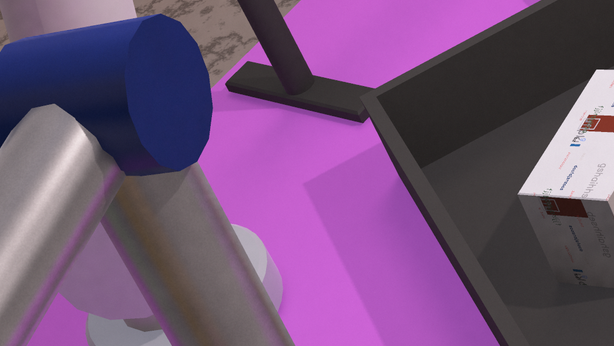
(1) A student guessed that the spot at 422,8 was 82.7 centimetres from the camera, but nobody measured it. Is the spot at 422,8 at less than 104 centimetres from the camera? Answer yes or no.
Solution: no
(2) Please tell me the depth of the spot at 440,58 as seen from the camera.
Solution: 132.2 centimetres
